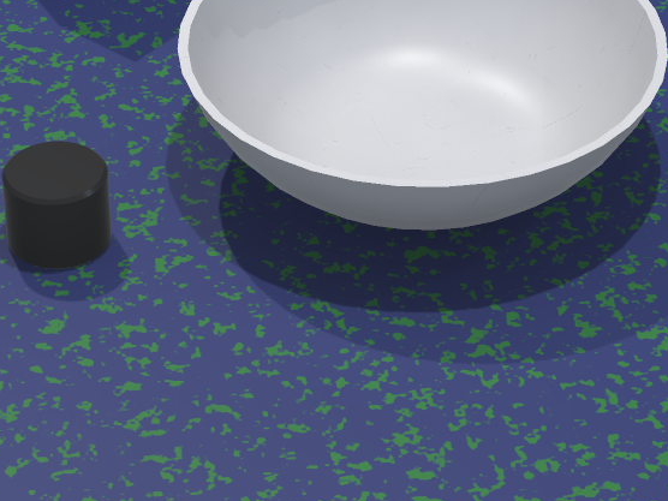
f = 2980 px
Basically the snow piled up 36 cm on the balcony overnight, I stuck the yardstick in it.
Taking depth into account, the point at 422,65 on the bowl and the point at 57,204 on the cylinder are 14.3 cm apart.
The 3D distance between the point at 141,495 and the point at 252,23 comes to 18.7 cm.
